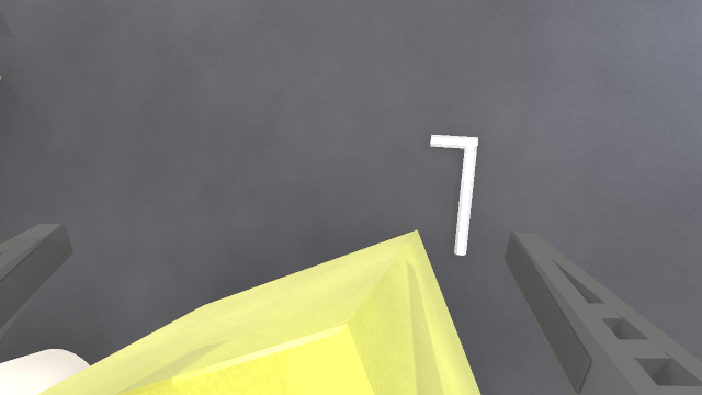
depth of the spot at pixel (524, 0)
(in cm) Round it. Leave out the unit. 14
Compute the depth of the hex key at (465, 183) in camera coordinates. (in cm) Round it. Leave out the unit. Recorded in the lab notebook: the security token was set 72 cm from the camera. 15
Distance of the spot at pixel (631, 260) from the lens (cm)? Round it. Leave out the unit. 14
